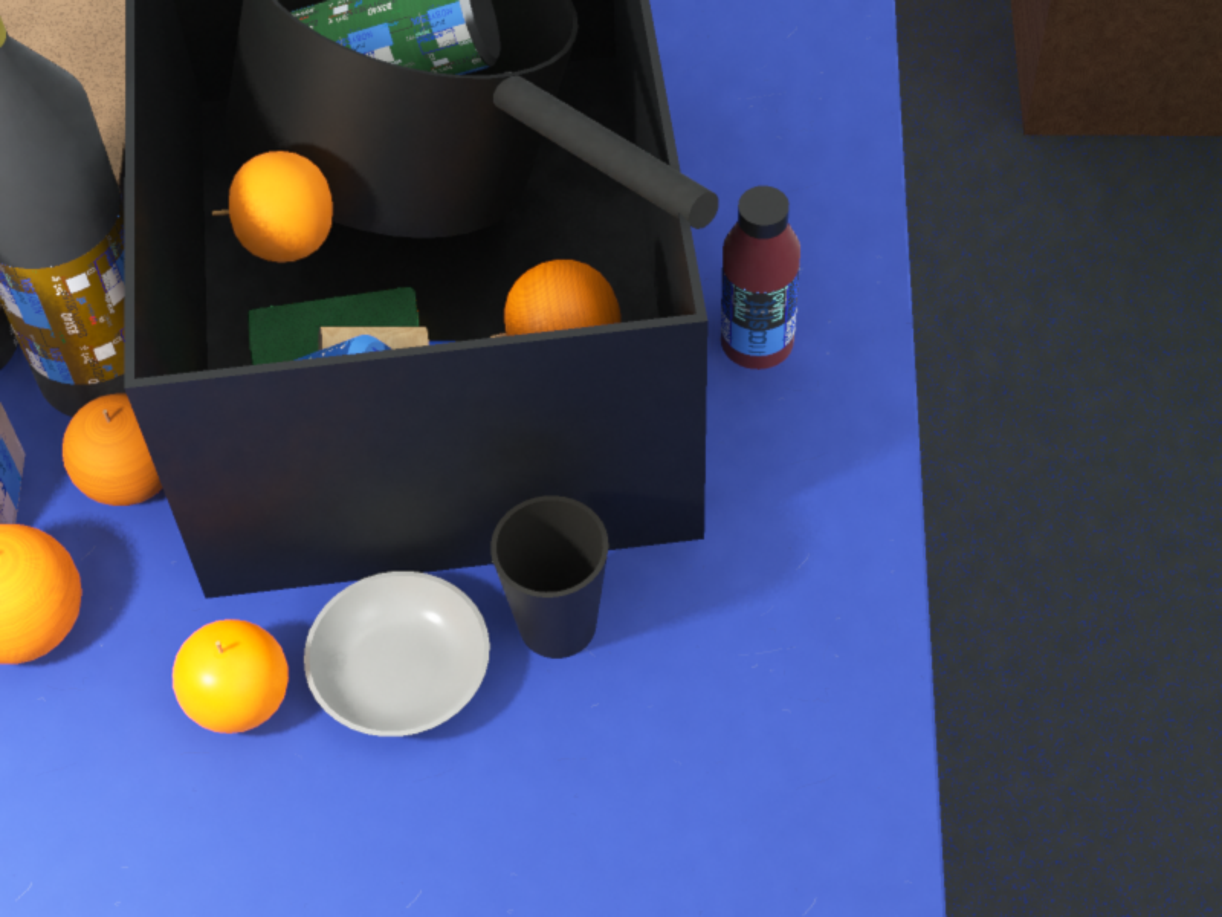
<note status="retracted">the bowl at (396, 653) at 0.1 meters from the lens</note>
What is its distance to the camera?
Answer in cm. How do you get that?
Actual size: about 10.5 cm
Edges: (304, 654), (488, 654)
Apparent size = 488 - 304 = 184 px
Focal length: about 2140 px
Depth = focal length * actual size / apparent size = 2140 * 10.5 / 184 = 122.1 cm
